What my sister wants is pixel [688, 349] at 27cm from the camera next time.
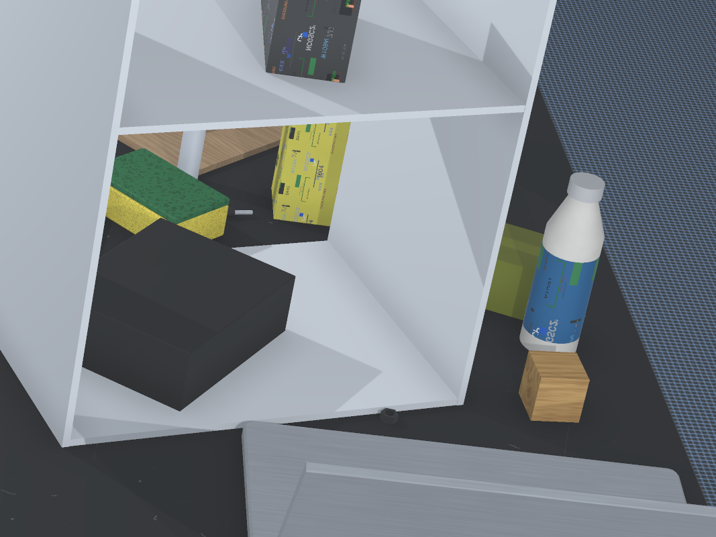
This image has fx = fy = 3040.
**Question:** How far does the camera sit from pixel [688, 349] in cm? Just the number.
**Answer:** 450

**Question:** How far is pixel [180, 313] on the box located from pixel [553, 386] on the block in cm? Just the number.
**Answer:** 32

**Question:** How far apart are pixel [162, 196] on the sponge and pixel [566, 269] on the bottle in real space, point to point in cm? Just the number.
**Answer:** 36

